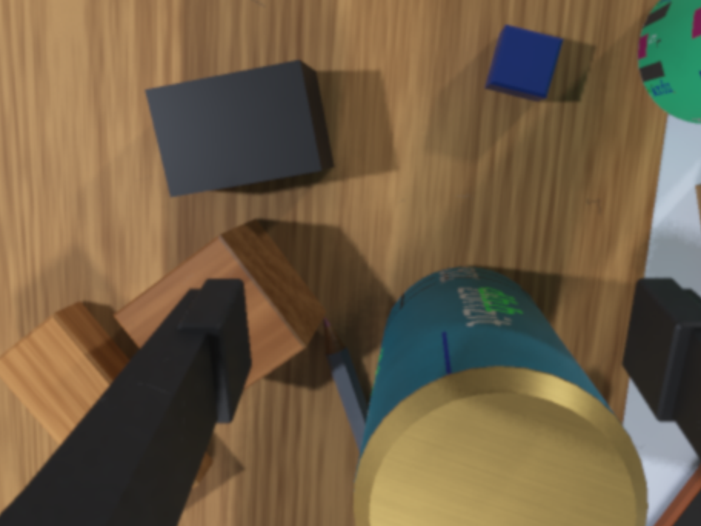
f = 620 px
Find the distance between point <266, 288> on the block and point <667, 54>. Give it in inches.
6 in.
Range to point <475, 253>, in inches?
9.7 in.
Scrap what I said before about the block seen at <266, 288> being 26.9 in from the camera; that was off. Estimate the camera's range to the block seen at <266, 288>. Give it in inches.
8.5 in.
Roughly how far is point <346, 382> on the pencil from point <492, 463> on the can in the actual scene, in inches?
4.9 in.
